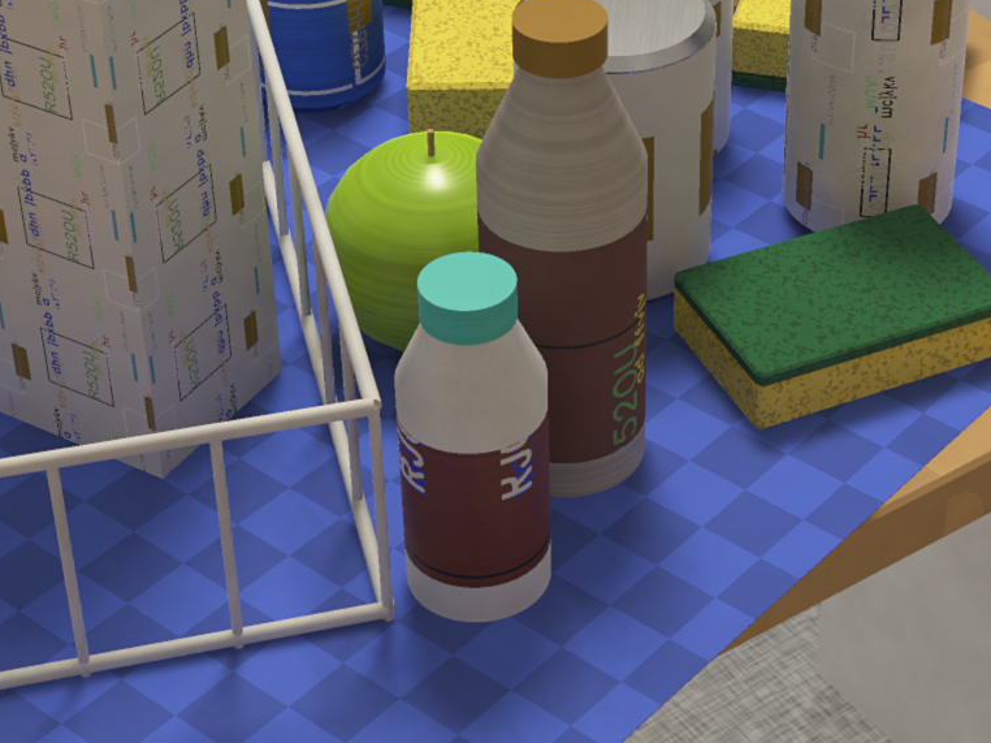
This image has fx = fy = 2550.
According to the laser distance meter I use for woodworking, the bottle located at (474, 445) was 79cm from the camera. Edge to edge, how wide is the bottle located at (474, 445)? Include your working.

Depth = 79.0 cm (given)
Opposite edges: (398, 440), (547, 434)
Apparent span = √((547 − 398)² + (440 − 434)²) = 149 px
Real span = depth × apparent span ÷ focal length = 79.0 × 149 ÷ 2550 = 4.6 cm
